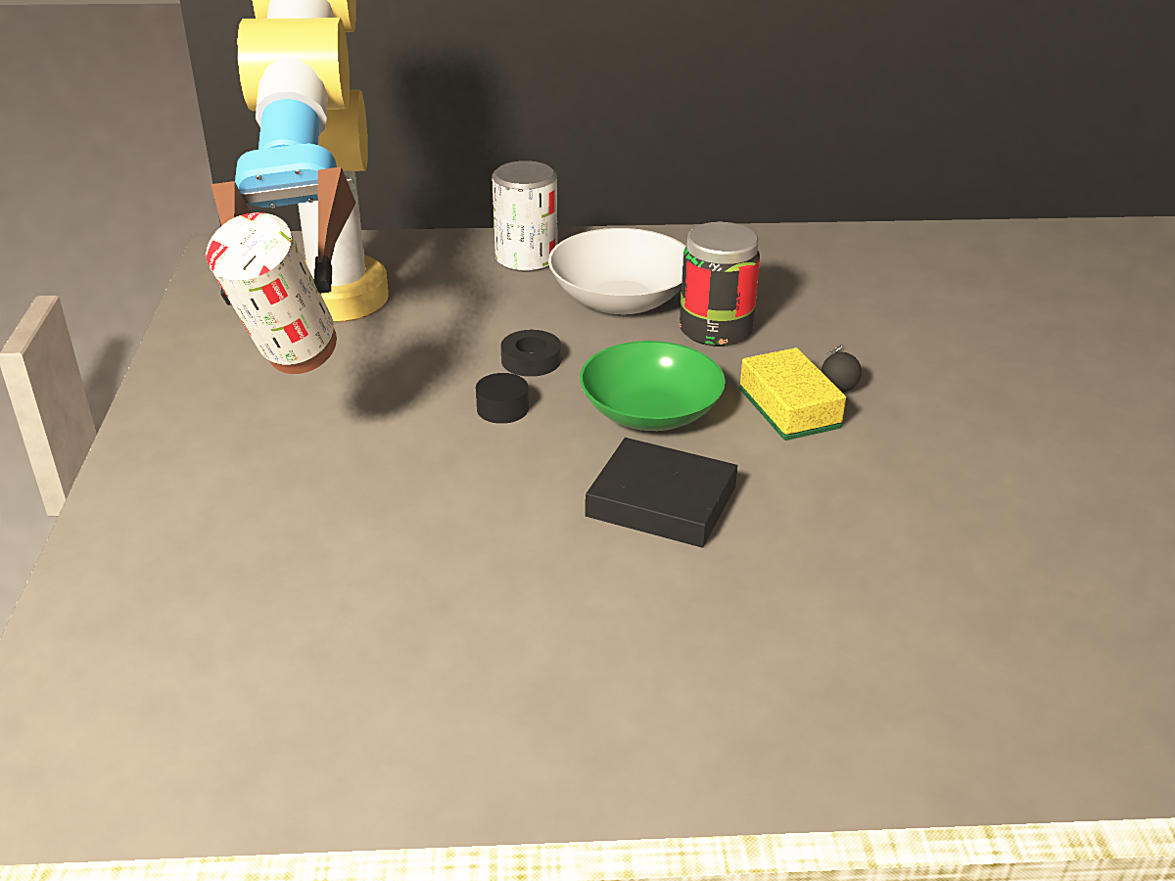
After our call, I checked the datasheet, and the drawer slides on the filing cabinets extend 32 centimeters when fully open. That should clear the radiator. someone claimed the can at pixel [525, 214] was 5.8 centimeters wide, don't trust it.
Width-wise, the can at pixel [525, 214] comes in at 7.2 centimeters.
